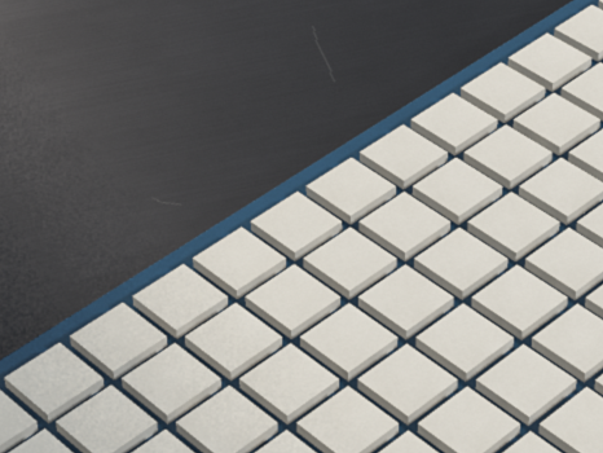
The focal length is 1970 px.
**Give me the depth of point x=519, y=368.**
I'd say 448 mm.

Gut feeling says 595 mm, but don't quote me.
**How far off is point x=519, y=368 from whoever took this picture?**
Its depth is about 448 mm.

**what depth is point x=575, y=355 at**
451 mm.

